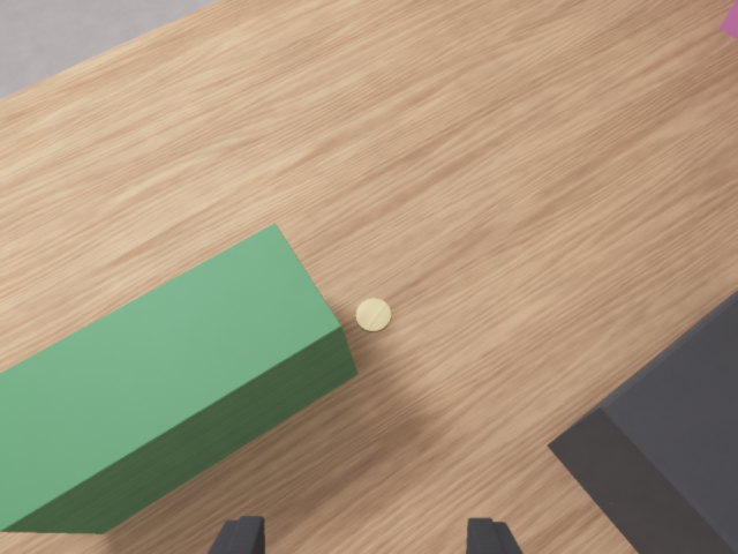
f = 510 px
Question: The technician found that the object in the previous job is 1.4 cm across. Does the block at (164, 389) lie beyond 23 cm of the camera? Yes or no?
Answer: No.

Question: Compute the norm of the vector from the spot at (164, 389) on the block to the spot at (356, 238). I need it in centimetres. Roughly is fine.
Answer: About 14 cm.

